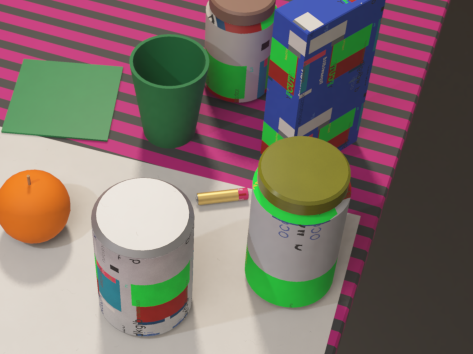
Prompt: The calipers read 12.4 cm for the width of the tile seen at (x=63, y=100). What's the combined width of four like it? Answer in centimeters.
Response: 49.6 cm

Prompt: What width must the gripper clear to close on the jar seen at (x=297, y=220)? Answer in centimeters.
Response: About 8.8 cm

